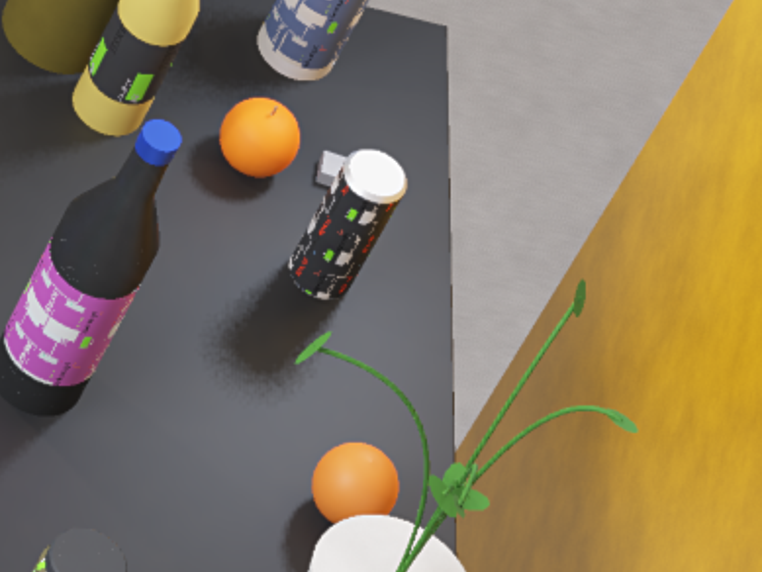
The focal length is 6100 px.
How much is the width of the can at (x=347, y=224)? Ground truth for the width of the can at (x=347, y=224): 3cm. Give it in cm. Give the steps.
Actual size ≈ 3.0 cm, as given
Answer: 3.0 cm
